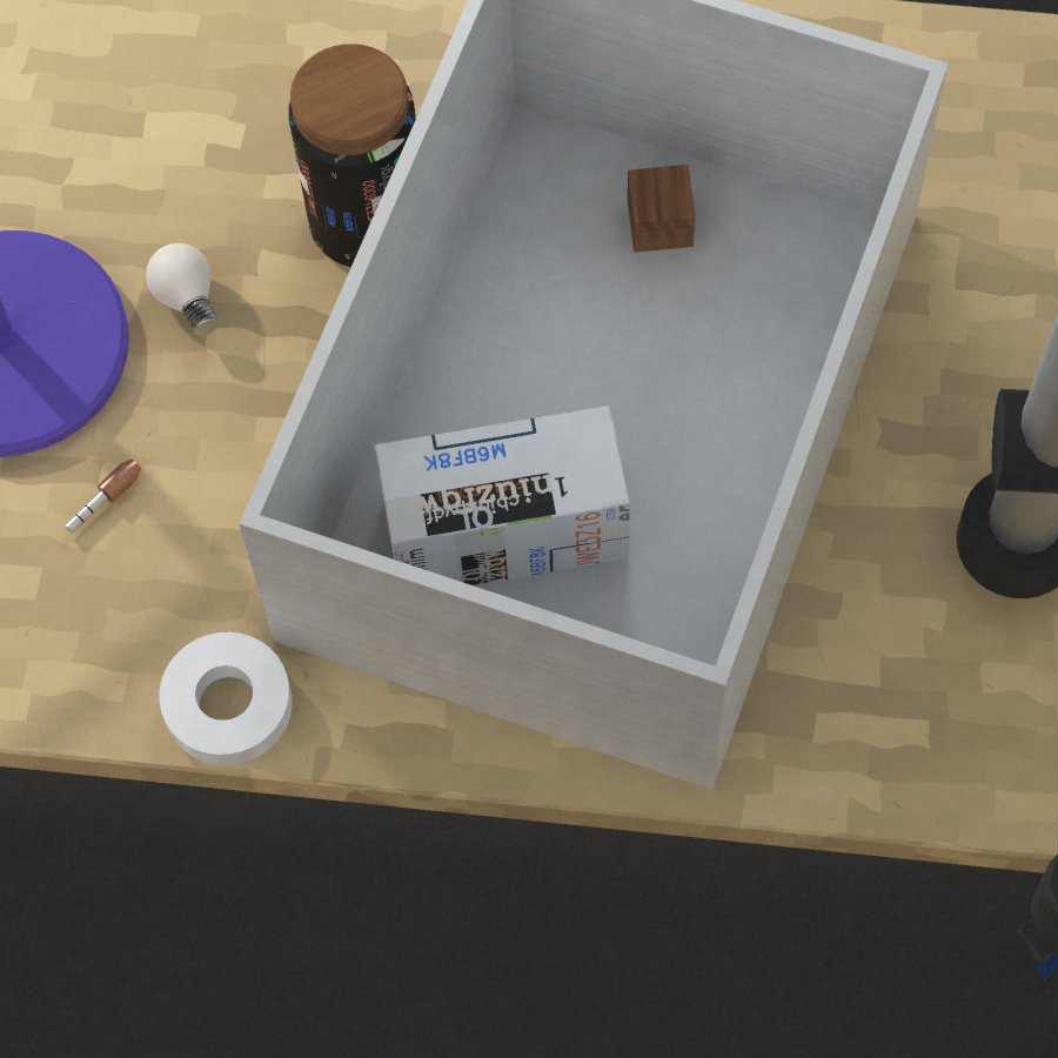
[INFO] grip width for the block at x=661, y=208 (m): 0.04
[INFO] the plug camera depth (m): 1.63
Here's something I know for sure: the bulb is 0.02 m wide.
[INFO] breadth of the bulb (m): 0.02
